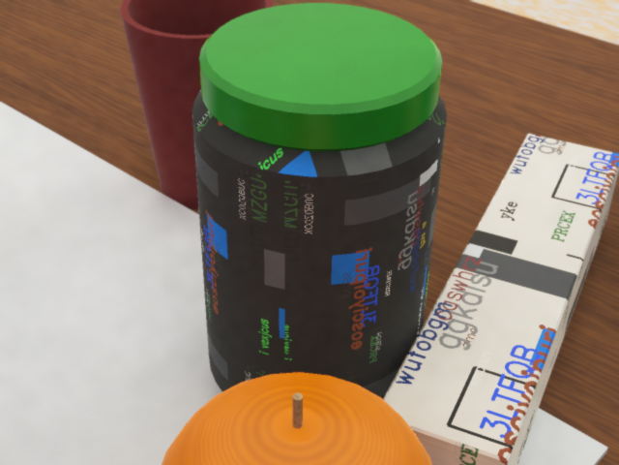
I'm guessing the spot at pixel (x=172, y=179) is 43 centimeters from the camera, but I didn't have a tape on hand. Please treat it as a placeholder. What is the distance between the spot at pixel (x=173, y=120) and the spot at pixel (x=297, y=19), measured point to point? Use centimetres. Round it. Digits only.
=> 13
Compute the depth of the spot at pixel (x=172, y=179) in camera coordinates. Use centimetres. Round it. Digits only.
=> 44
